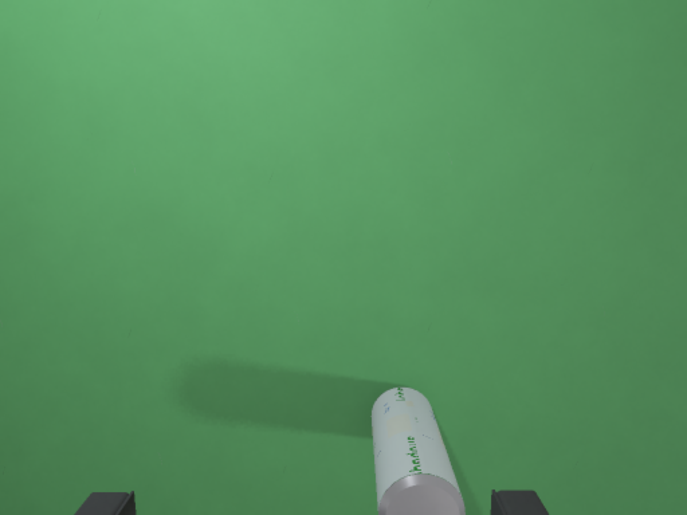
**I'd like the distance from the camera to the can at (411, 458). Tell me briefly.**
It's roughly 309 mm from the lens.

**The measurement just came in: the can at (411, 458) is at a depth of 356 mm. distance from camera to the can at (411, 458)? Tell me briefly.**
Using the given value, 356 mm.

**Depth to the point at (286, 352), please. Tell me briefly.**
481 mm from the camera.

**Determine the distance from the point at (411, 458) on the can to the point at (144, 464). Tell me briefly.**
I get 305 mm.

